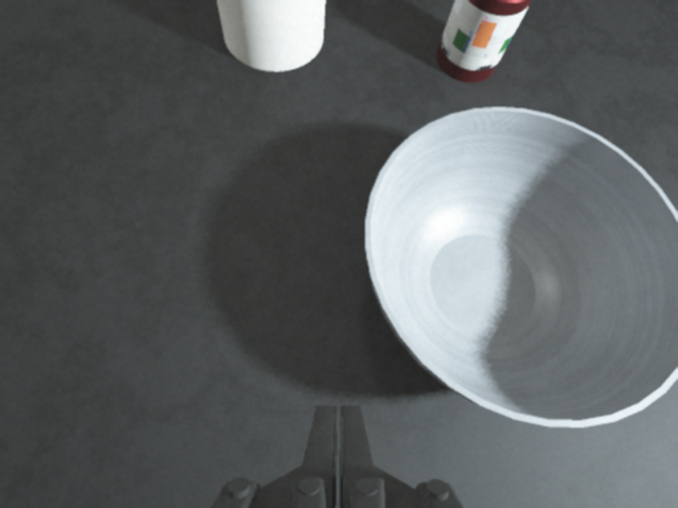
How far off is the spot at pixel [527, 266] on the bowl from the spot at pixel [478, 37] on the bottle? approx. 18.9 cm
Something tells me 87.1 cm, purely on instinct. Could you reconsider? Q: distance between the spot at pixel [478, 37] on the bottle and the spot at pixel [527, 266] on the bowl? approx. 18.9 cm
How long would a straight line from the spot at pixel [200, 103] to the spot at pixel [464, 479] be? approx. 34 cm
